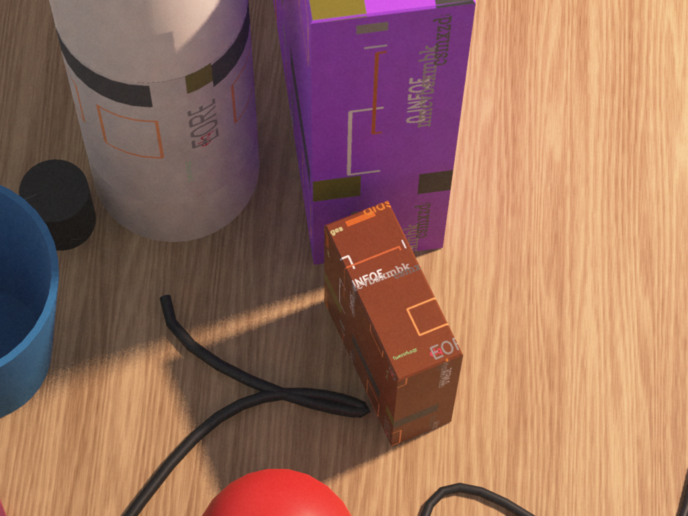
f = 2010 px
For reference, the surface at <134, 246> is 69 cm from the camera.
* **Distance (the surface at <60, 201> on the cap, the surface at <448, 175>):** 13 cm
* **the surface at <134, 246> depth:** 69 cm
